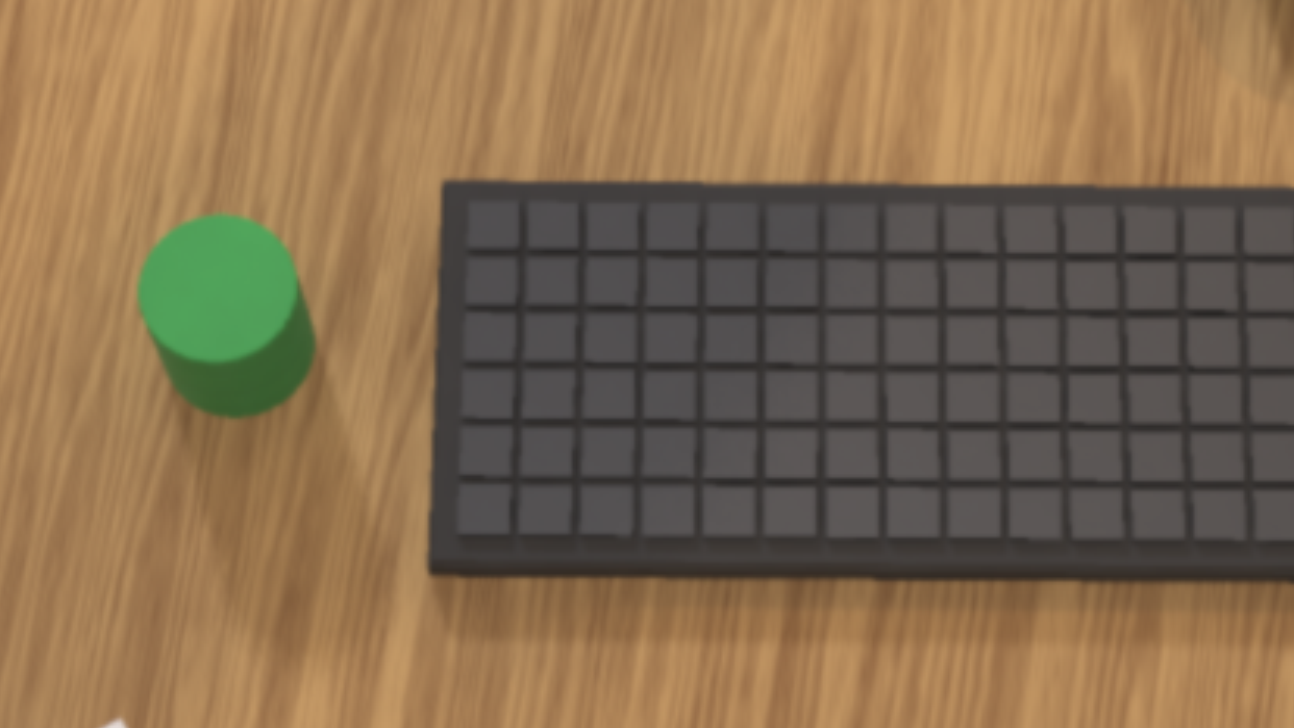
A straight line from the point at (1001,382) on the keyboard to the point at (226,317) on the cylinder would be 24.2 centimetres long.
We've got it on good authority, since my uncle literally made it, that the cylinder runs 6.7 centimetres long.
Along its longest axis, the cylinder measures 6.7 centimetres.
